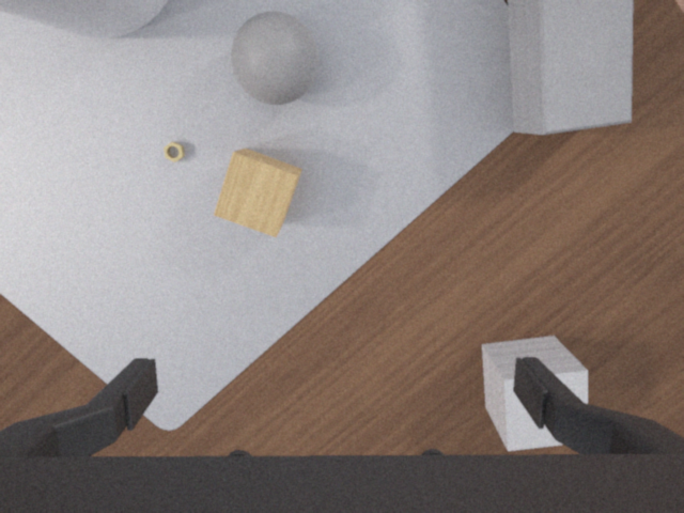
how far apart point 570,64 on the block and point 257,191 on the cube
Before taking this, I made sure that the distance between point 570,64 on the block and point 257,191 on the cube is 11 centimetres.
11 centimetres
